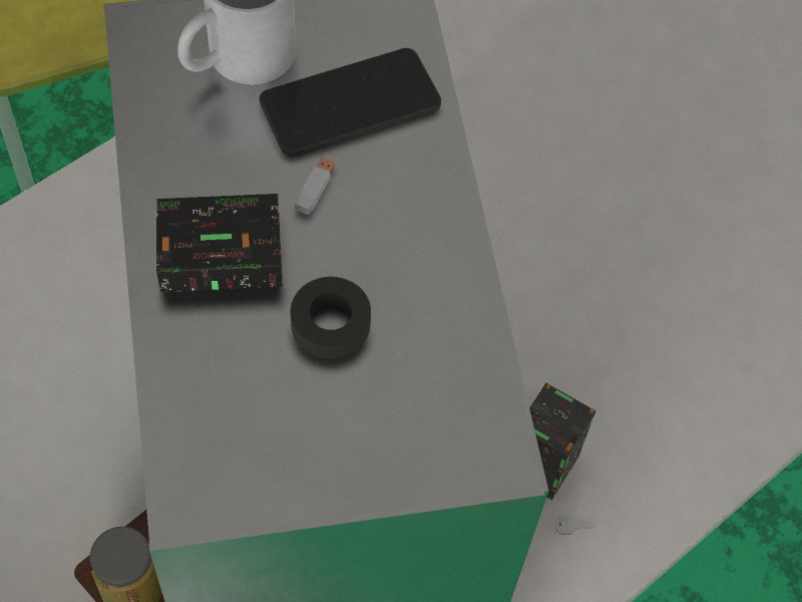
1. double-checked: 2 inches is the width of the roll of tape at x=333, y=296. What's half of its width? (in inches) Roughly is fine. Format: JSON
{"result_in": 1}
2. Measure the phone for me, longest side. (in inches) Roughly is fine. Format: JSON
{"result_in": 5}
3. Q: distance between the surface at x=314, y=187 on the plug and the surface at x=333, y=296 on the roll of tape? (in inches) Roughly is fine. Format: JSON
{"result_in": 4}
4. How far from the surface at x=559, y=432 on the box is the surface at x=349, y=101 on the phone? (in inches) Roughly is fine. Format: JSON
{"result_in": 19}
